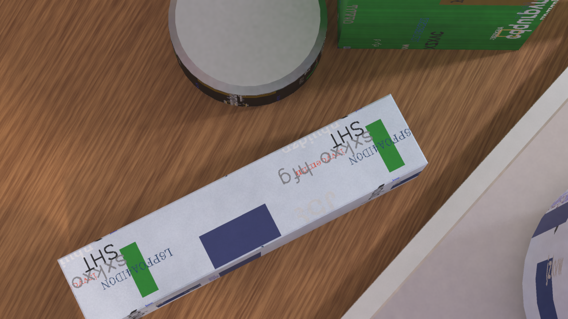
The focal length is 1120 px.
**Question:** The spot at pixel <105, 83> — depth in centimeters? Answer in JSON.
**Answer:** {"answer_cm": 62.3}

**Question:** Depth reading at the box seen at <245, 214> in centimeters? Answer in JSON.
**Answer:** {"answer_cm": 56.6}

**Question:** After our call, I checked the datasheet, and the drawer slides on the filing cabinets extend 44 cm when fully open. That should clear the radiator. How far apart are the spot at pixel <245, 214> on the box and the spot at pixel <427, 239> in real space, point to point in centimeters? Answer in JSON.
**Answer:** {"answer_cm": 10.1}

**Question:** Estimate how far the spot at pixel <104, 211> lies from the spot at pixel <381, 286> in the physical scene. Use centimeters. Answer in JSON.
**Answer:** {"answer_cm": 15.5}

